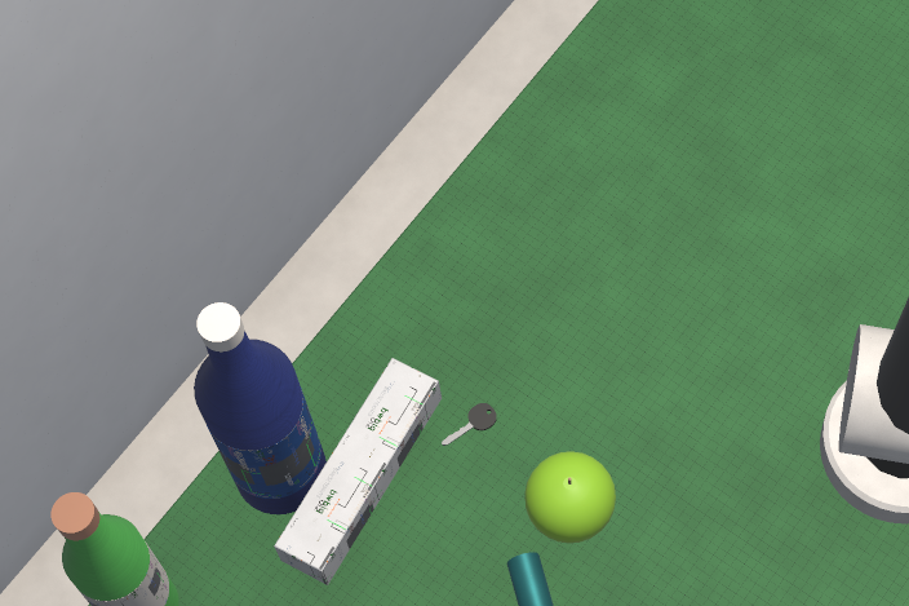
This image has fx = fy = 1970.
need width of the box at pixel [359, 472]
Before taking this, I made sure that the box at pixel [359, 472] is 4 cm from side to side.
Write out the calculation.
Real size = 4.0 cm (your figure)
There's nothing to calculate: the width is 4.0 cm.
